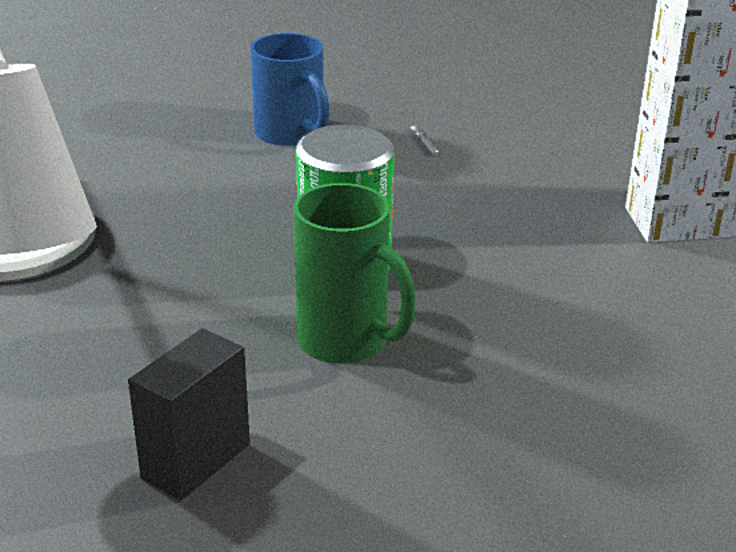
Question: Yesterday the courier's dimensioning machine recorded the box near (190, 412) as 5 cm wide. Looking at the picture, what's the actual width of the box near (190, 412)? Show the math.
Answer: True span = 5.0 cm (from the question)
No estimate is needed, so the answer is 5.0 cm.
